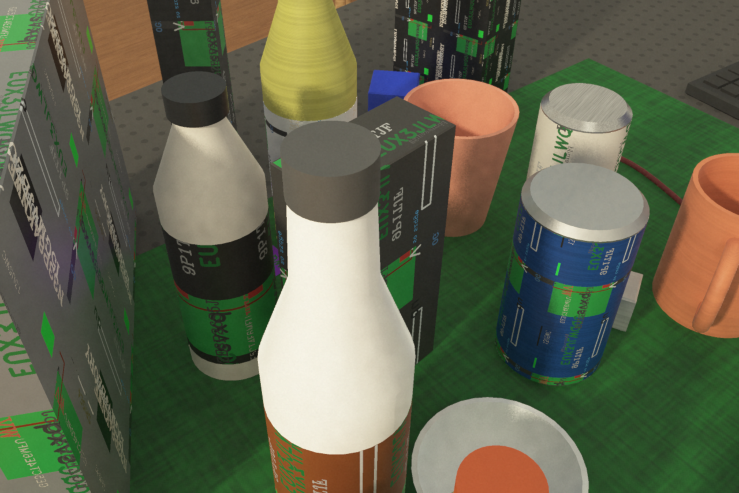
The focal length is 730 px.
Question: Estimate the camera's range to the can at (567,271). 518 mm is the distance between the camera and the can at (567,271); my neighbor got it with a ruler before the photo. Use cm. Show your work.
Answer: Distance from the camera = 51.8 cm (your figure)
There's nothing to calculate: the depth is 51.8 cm.
